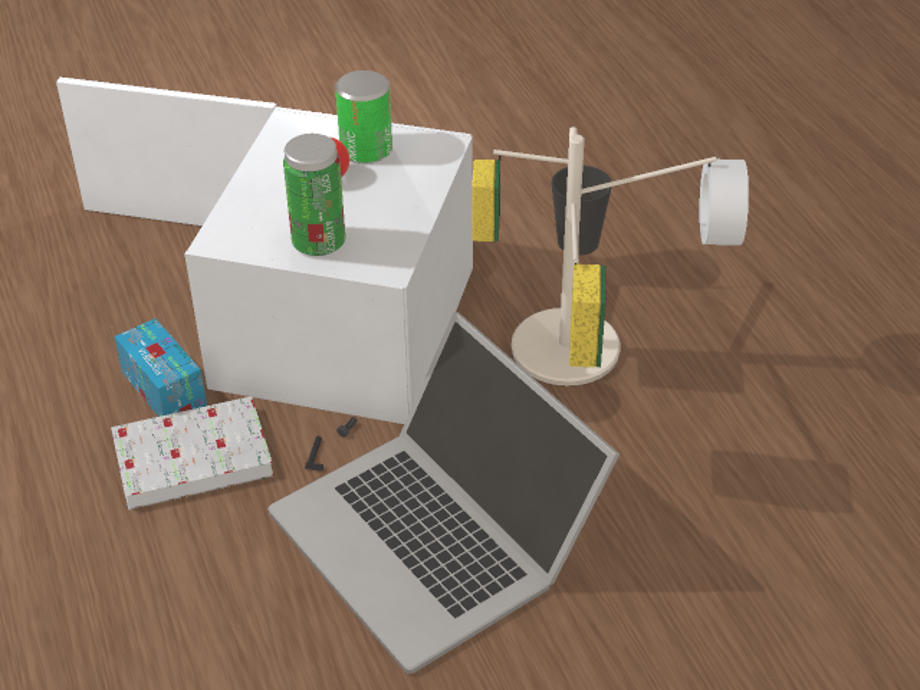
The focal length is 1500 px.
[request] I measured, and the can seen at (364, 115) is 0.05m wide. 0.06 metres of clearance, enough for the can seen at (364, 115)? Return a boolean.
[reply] true
